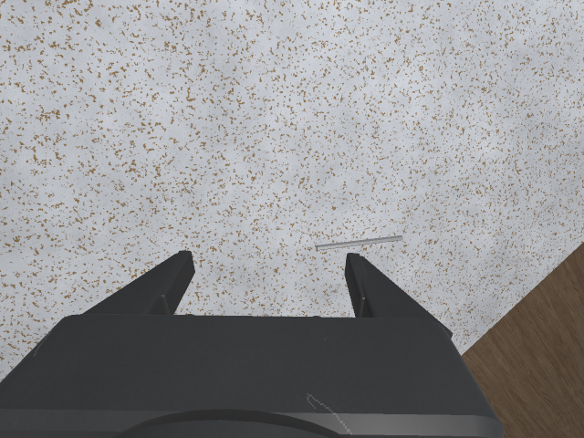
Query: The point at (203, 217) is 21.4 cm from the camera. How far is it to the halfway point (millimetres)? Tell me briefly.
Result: It works out to 107 mm.
